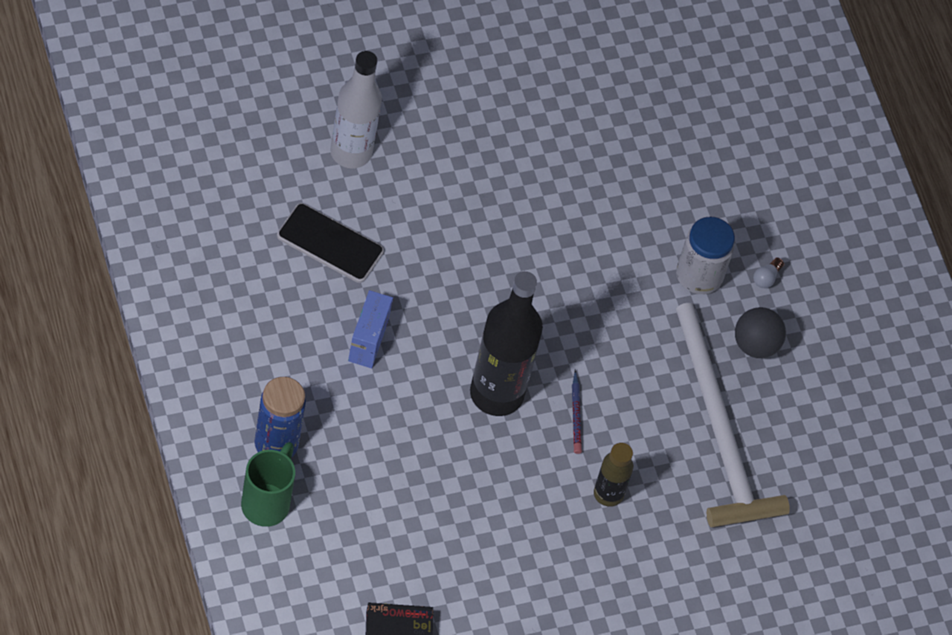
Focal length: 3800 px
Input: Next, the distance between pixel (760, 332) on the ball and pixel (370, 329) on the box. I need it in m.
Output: 0.54
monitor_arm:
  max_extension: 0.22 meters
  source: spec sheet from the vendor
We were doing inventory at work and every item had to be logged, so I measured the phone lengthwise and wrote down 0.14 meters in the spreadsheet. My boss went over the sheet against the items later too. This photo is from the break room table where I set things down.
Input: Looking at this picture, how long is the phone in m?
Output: 0.14
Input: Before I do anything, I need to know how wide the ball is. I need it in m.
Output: 0.07
